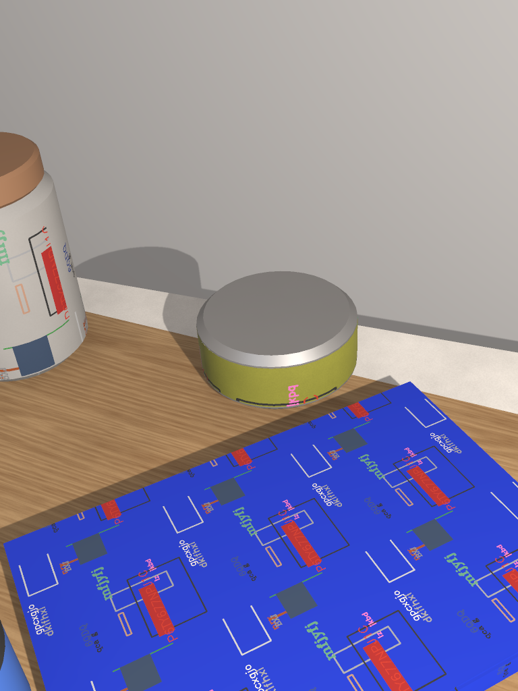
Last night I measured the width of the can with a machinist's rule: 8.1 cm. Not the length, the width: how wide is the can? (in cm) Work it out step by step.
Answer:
Real size = 8.1 cm, as given
No estimate is needed, so the answer is 8.1 cm.
